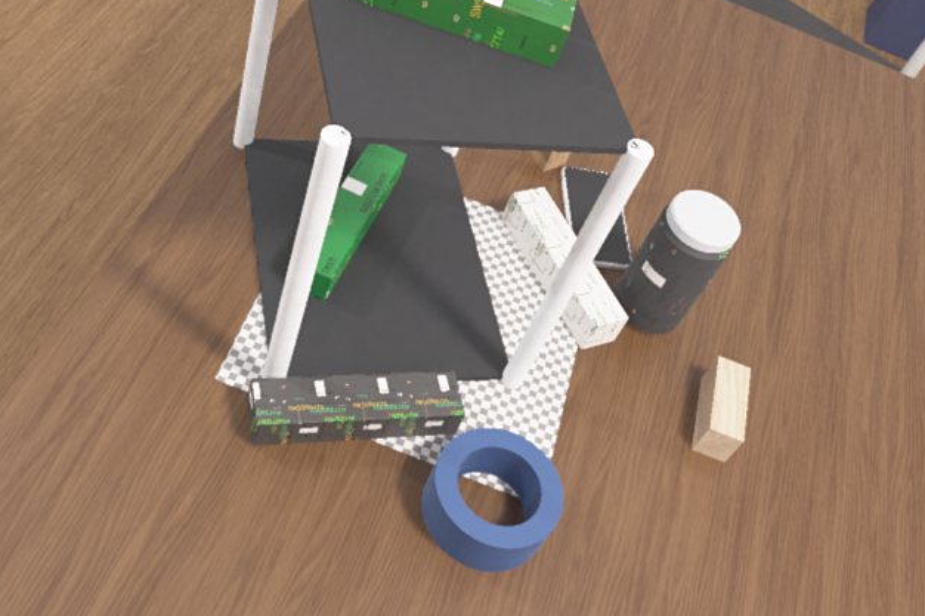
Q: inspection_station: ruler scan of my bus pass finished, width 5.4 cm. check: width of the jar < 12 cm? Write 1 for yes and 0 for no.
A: 1
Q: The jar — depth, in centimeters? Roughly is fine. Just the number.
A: 106
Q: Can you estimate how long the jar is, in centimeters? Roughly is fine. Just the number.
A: 16
